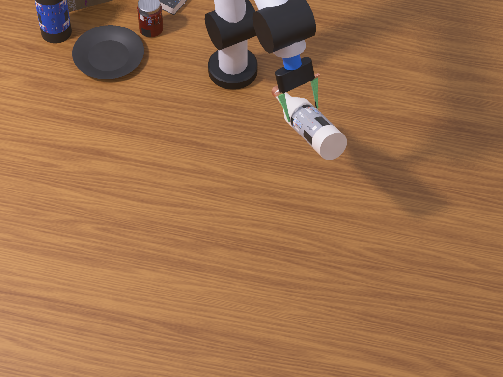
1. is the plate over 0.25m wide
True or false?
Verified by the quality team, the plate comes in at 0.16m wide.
False.
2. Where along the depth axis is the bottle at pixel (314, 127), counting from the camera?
2.48m.
